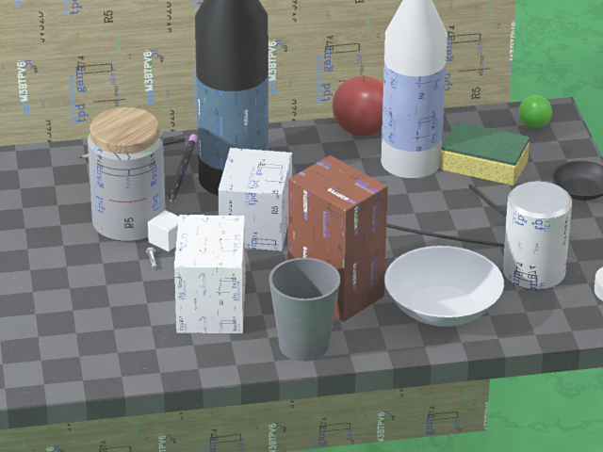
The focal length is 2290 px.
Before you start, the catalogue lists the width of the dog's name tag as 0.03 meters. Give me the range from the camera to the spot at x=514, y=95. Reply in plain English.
Roughly 4.67 meters from the viewpoint.
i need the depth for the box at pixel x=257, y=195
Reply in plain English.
Close to 2.71 meters.
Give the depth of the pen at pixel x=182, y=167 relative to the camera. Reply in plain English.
Approximately 2.88 meters.
